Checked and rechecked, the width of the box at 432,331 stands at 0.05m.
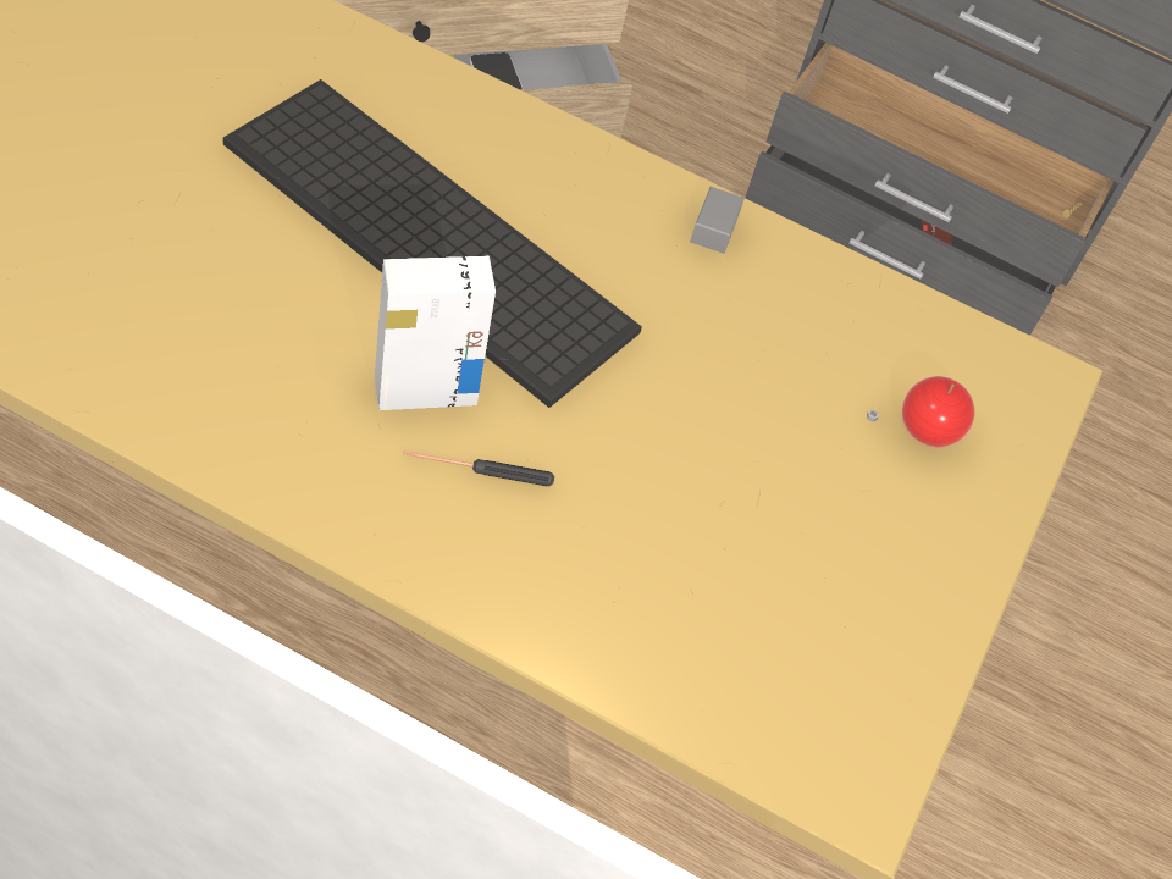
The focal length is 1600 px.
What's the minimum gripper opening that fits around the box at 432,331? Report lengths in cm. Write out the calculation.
True span = 5.0 cm, as given
So the width is 5.0 cm.
